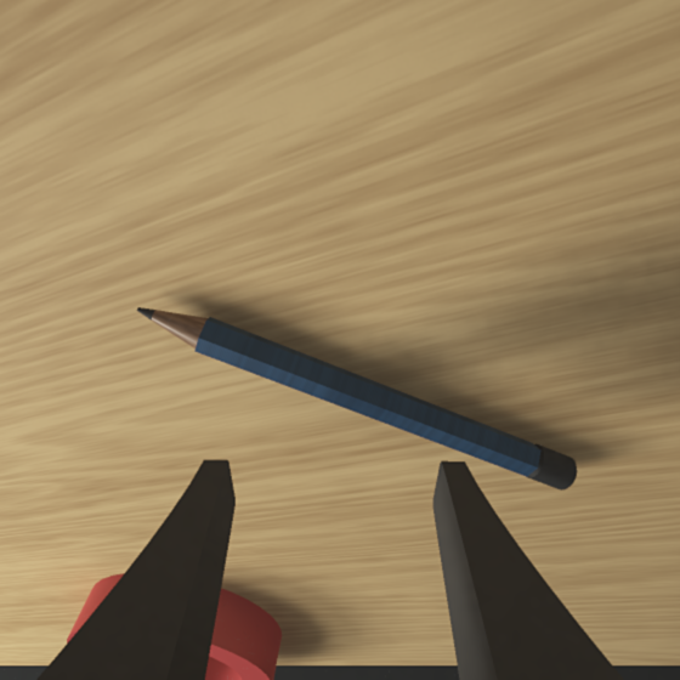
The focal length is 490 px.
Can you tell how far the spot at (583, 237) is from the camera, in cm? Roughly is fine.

Around 10 centimeters.

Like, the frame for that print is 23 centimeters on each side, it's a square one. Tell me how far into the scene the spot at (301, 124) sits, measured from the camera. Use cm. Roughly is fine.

I'd say 10 centimeters.

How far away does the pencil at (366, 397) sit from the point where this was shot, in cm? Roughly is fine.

I'd say 13 centimeters.

